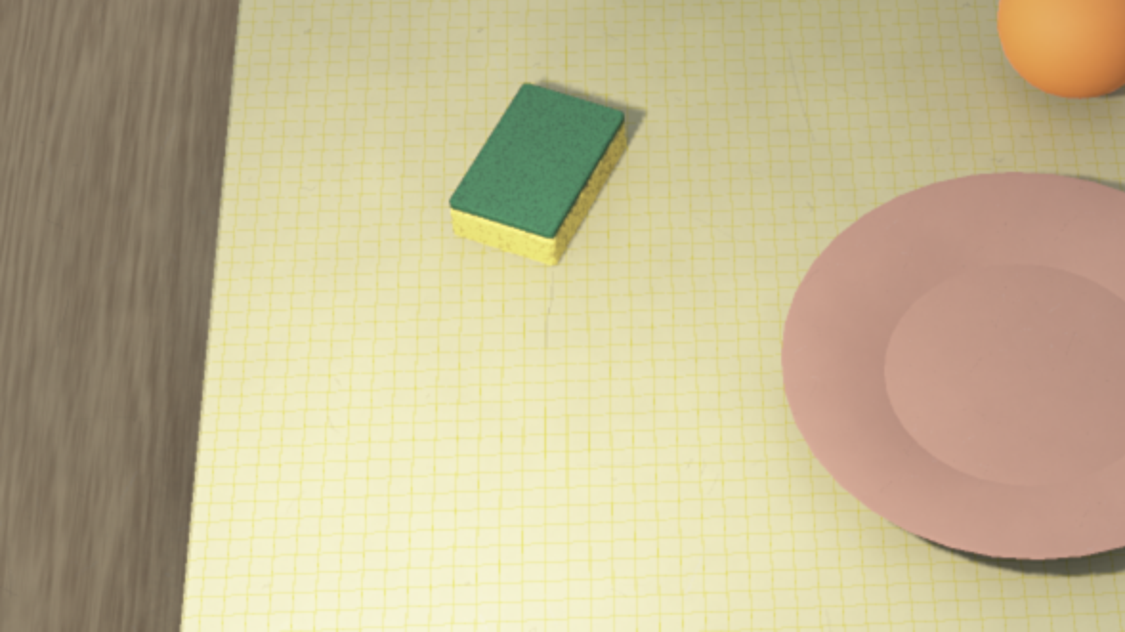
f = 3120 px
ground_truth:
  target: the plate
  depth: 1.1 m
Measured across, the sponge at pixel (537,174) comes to 0.05 m.
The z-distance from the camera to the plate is 1.1 m.
